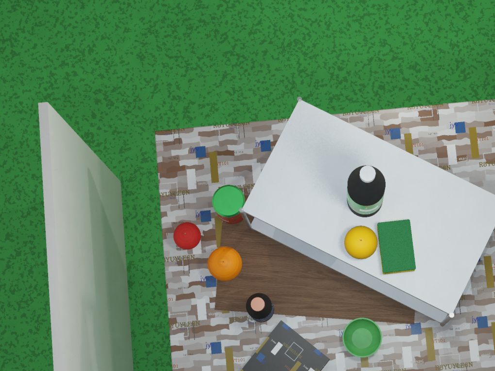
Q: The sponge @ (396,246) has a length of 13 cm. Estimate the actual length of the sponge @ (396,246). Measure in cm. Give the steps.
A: True size: about 13.0 cm, as given
No estimate is needed, so the answer is 13.0 cm.
